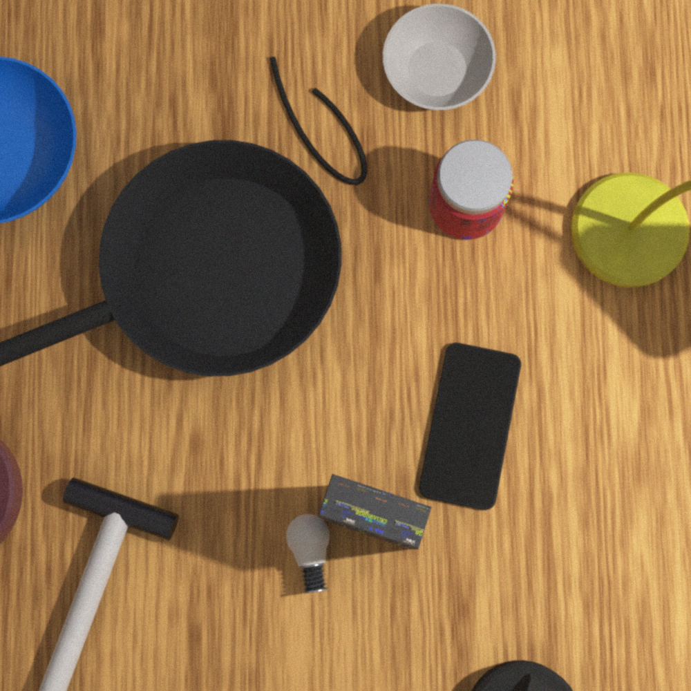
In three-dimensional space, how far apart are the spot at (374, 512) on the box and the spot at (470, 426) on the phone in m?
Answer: Approximately 0.213 m.
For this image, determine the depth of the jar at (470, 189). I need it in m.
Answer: The camera is 1.112 m from the jar at (470, 189).
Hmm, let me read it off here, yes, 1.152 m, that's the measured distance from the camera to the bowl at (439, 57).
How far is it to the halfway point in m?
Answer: Going by the figure you gave, it's 0.576 m.
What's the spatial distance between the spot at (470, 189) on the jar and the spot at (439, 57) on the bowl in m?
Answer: It comes to 0.187 m.
